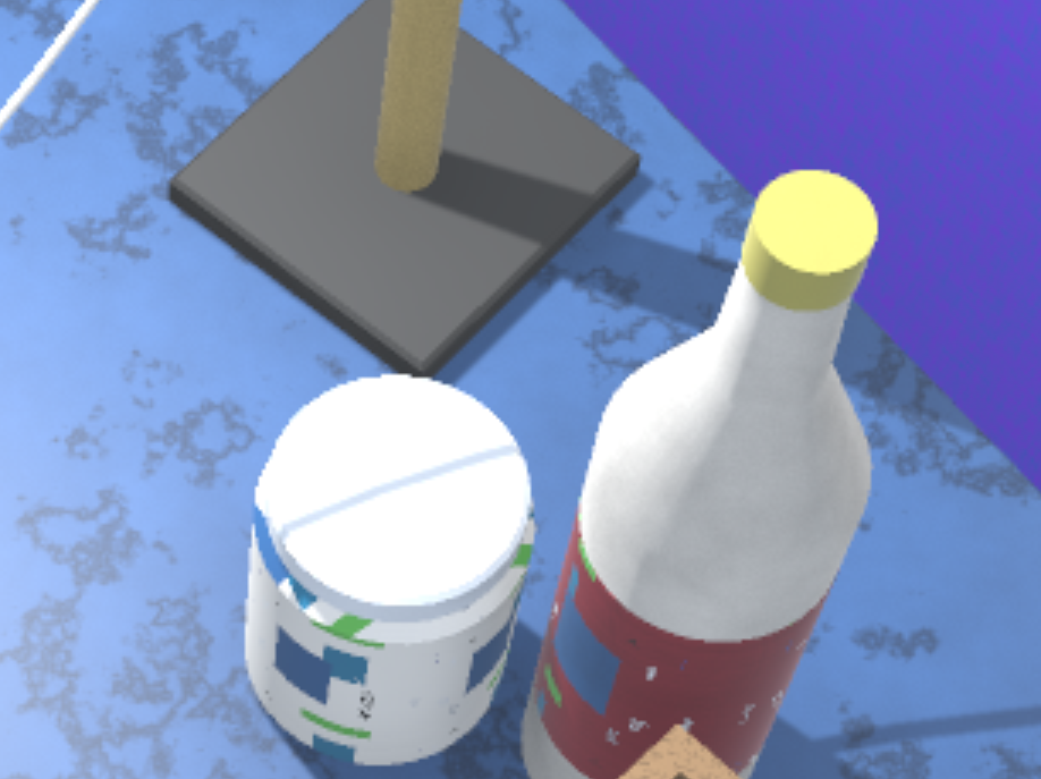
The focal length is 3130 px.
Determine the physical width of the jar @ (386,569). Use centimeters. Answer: 8.2 cm
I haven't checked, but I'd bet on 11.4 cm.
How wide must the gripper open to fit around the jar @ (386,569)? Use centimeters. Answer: 8.2 cm
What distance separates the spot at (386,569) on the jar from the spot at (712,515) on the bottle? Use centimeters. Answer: 12.5 cm
